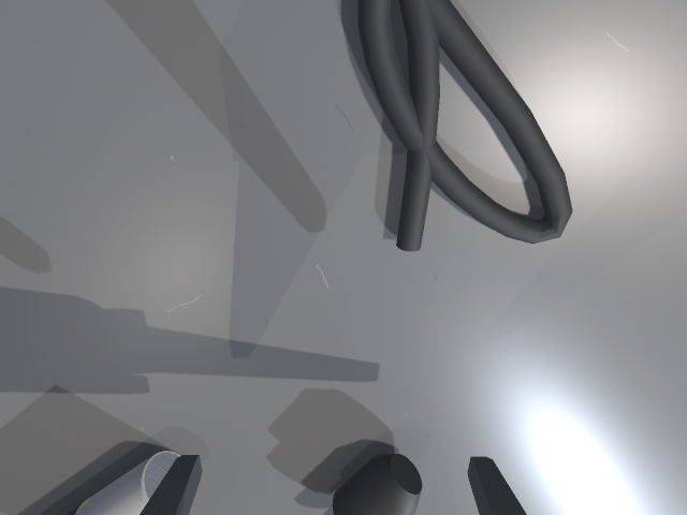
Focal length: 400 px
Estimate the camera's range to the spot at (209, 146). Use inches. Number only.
3.7
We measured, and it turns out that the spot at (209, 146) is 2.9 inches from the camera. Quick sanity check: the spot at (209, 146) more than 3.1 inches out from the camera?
no
